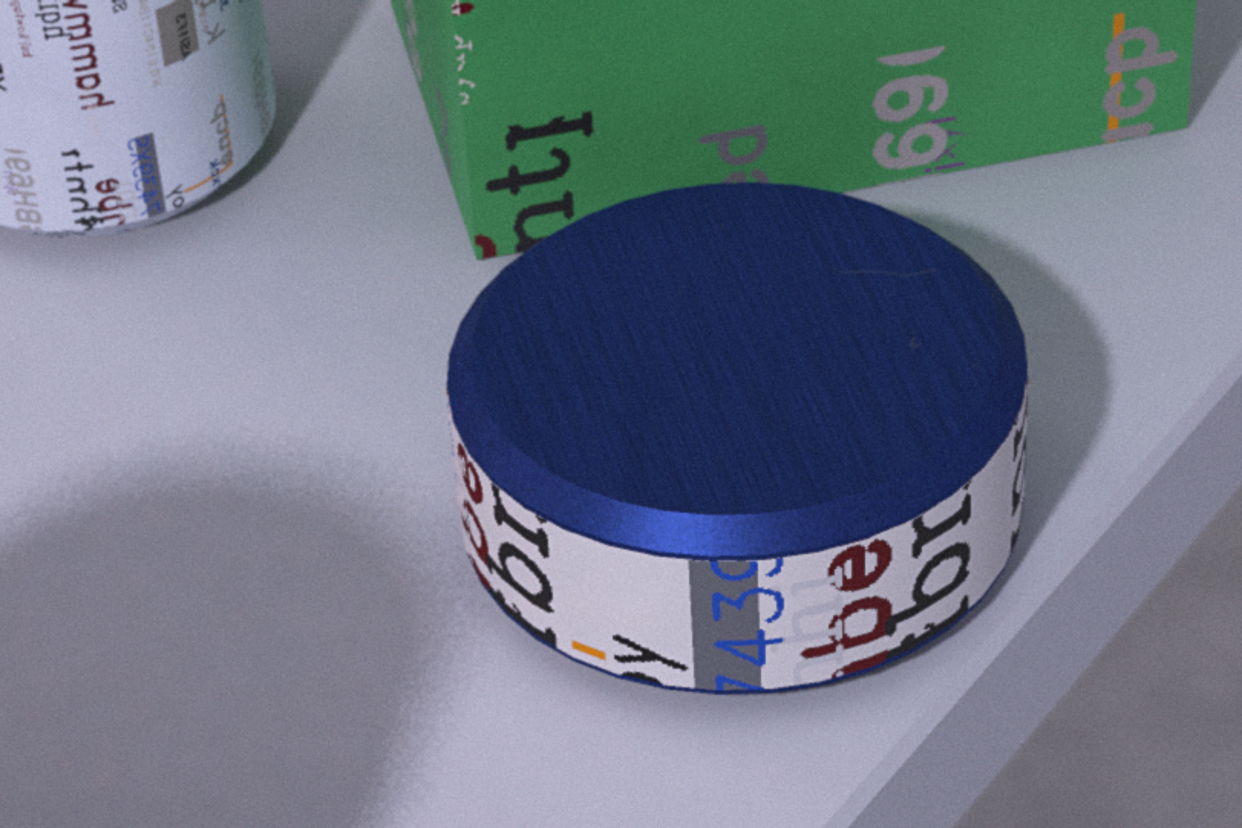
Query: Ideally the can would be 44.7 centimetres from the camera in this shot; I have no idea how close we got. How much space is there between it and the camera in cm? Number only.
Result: 50.2
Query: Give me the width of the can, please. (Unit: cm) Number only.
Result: 8.2
